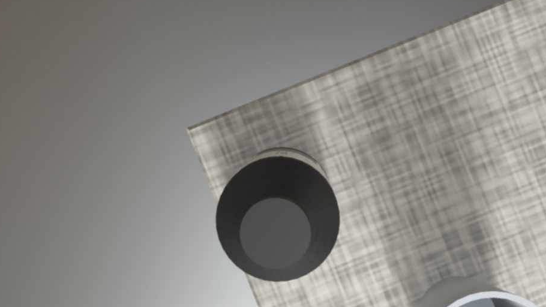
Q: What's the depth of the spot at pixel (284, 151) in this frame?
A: 22.7 inches
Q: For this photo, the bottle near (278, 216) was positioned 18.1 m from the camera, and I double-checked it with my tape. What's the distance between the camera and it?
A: About 18.1 inches, going by the photo. Is 18.1 m a typo?
